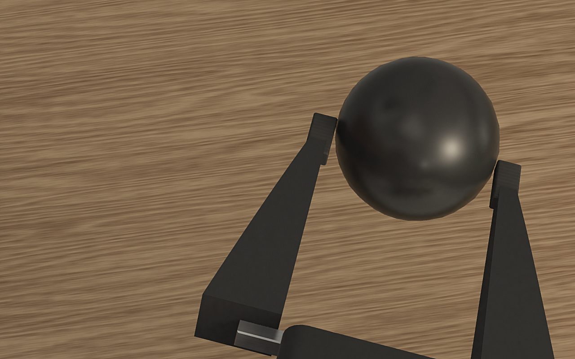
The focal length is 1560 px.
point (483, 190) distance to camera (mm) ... 2333
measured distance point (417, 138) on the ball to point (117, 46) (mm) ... 2057
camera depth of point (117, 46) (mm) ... 2618
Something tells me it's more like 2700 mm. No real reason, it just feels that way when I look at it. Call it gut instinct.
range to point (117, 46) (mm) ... 2618
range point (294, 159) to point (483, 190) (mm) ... 1753
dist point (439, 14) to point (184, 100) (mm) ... 458
